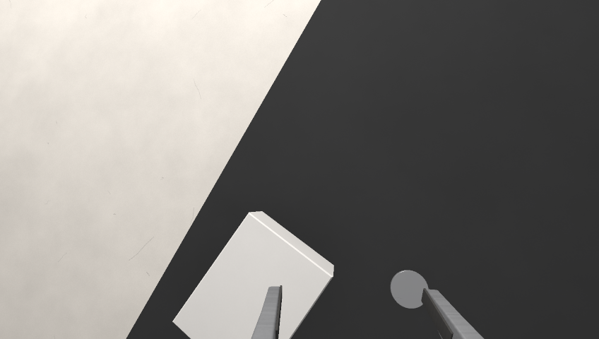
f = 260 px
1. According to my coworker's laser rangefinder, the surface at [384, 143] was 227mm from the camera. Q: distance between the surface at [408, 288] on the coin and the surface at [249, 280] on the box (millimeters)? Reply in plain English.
Straight-line distance, the surface at [408, 288] on the coin to the surface at [249, 280] on the box: 124mm.
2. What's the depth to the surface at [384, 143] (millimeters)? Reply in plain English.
The surface at [384, 143] sits 227mm from the camera.
